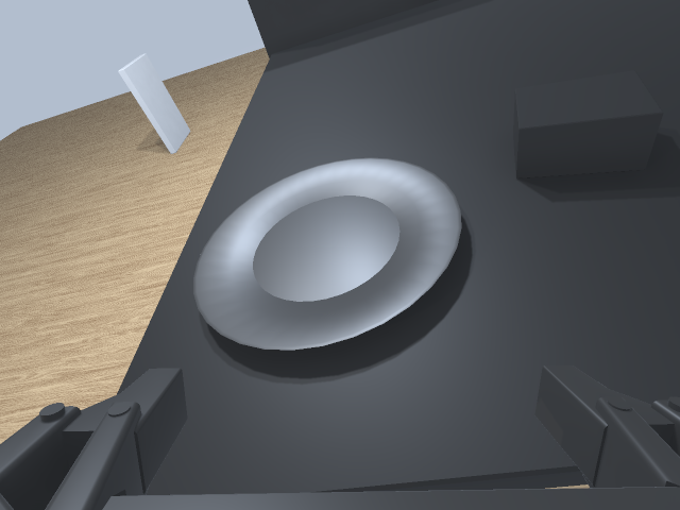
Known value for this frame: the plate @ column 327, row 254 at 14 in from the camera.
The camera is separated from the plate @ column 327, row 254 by 14 in.
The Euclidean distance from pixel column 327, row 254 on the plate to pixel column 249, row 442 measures 6.9 in.
